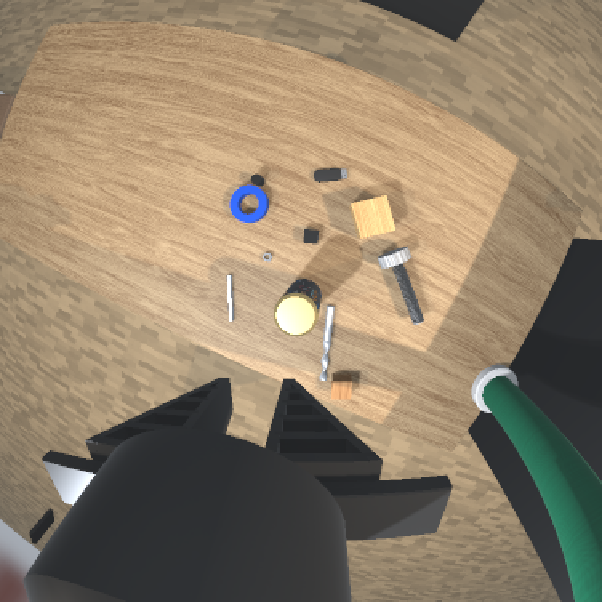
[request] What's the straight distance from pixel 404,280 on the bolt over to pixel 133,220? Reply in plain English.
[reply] The 3D distance between pixel 404,280 on the bolt and pixel 133,220 comes to 0.456m.
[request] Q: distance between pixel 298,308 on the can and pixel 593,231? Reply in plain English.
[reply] From pixel 298,308 on the can to pixel 593,231 it is 1.798m.
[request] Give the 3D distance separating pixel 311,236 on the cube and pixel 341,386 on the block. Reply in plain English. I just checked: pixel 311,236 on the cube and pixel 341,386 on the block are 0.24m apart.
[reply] A string stretched from pixel 311,236 on the cube to pixel 341,386 on the block would measure 0.24m.
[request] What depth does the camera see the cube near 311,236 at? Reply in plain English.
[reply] The depth of the cube near 311,236 is 0.483m.
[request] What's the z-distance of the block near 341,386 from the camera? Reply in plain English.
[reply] The range from the camera to the block near 341,386 is 0.513m.
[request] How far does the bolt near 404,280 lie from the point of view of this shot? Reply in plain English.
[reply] The camera sees the bolt near 404,280 at a depth of 0.471m.
